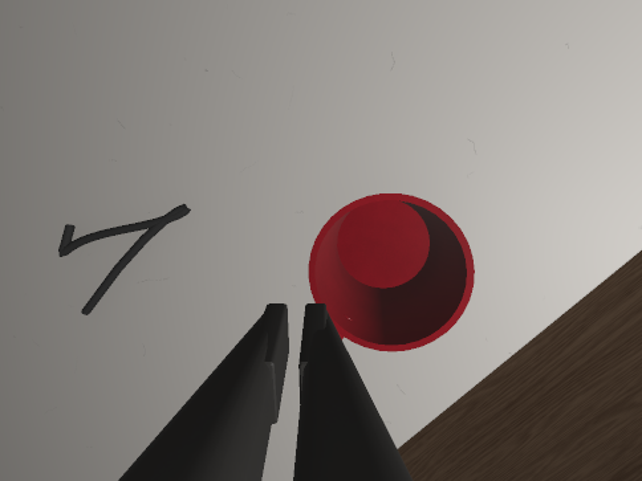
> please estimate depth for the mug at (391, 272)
23.4cm
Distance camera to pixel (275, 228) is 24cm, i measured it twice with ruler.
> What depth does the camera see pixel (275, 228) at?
24cm
